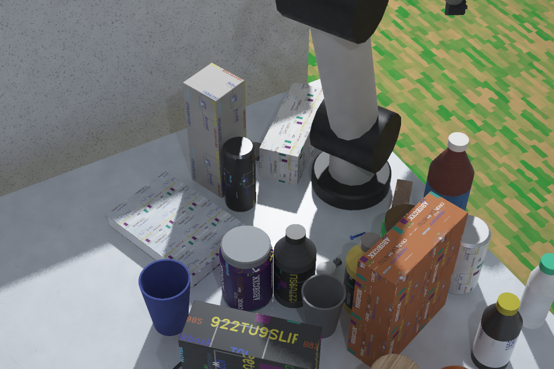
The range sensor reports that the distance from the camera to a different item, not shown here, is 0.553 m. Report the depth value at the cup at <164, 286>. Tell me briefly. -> 1.233 m or so.
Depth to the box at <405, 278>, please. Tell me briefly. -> Close to 1.05 m.
